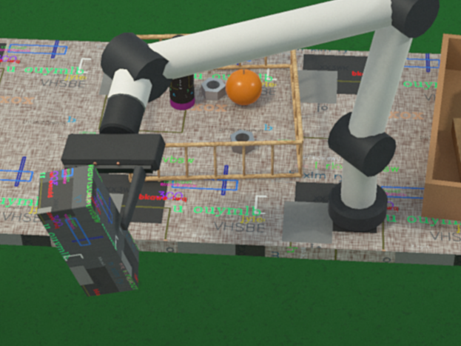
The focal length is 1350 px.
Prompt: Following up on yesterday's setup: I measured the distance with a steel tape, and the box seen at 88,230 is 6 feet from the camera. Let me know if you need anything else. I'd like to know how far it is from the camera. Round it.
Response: 6 feet

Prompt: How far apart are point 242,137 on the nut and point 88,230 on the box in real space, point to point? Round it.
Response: 2 feet

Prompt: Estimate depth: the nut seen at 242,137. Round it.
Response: 8 feet

